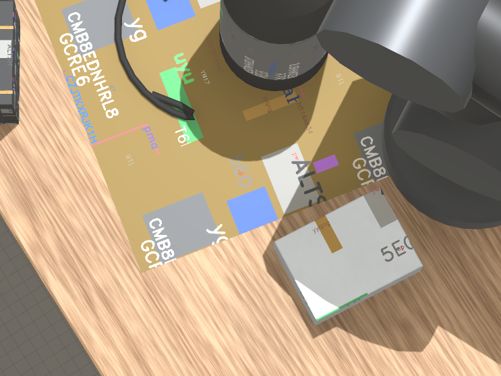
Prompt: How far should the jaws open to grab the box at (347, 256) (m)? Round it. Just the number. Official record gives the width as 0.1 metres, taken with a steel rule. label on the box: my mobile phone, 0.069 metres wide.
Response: 0.1

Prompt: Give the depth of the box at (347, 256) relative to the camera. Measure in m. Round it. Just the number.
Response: 2.1

